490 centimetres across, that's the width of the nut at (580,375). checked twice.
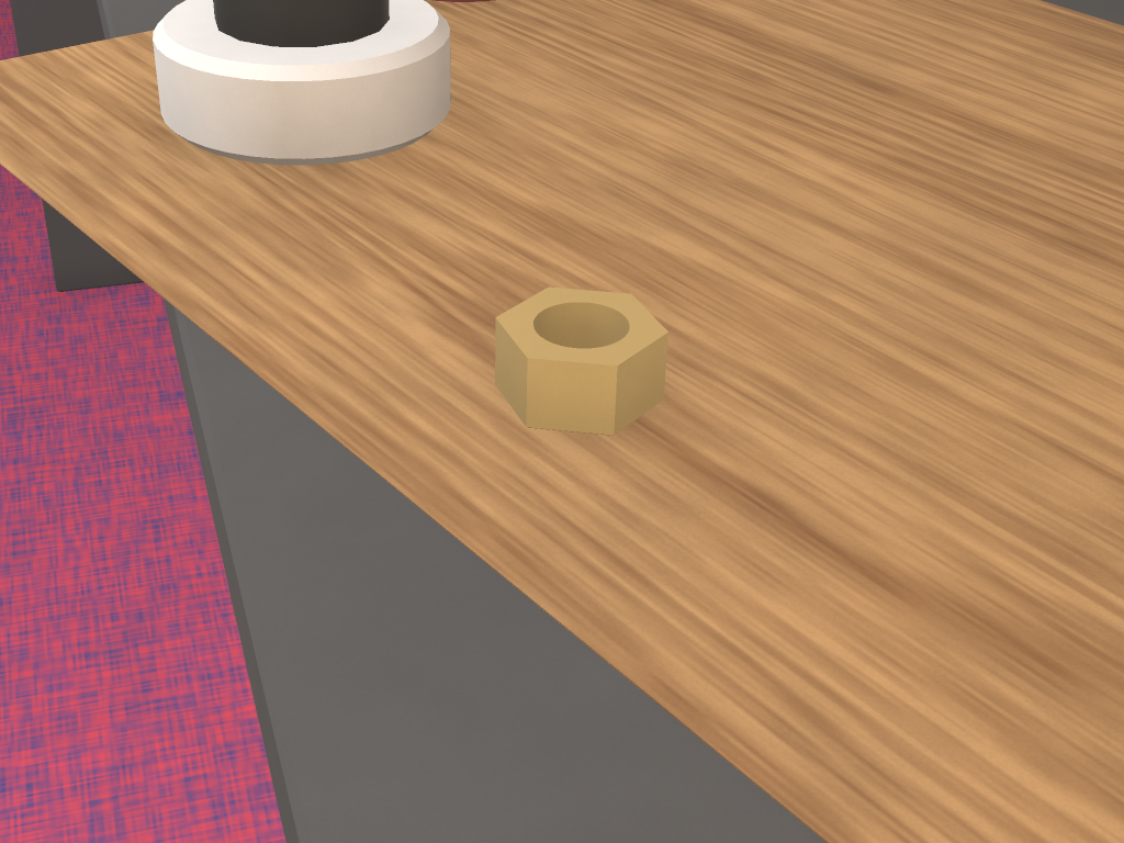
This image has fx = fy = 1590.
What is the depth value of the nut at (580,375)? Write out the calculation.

490 centimetres can't be right, so I'll go by the picture.
Actual size ~ 4.3 cm
Edges: (495, 354), (665, 368)
Size in pixels = sqrt((665 - 495)**2 + (368 - 354)**2) = 171 px
Depth = focal length * actual size / size in pixels = 1590 * 4.3 / 171 = 40.0 cm
